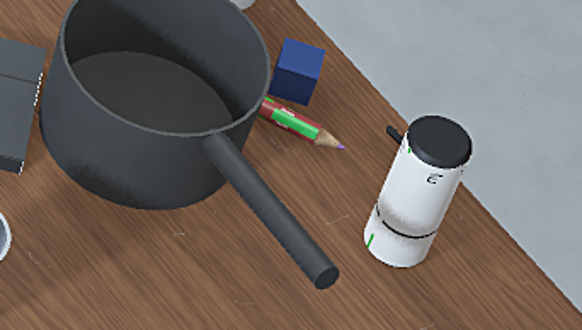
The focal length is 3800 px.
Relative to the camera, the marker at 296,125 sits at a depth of 3.07 m.
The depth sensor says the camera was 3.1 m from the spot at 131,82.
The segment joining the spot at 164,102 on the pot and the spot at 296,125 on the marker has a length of 0.11 m.
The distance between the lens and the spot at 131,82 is 3.1 m.
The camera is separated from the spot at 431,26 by 4.48 m.
